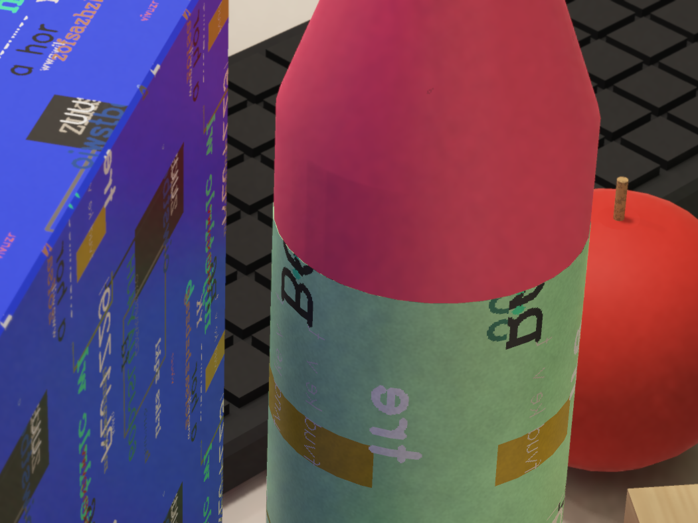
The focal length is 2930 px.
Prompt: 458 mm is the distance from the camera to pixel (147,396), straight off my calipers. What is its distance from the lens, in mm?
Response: 458 mm

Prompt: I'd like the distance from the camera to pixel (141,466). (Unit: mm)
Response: About 462 mm

